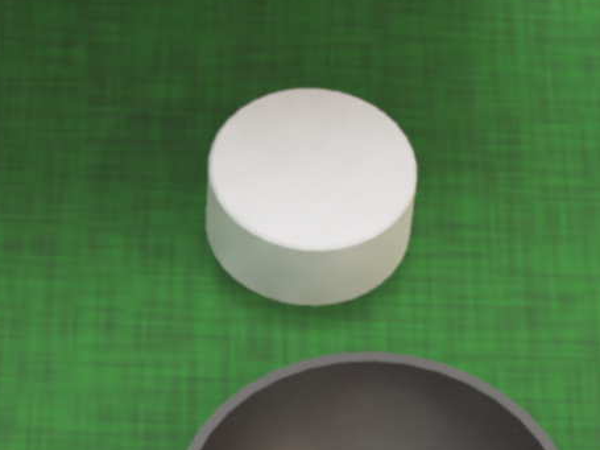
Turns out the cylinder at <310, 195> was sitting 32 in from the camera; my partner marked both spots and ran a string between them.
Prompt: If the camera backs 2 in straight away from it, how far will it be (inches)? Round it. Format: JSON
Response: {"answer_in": 34}

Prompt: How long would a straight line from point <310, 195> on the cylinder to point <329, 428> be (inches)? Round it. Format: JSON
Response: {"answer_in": 2}

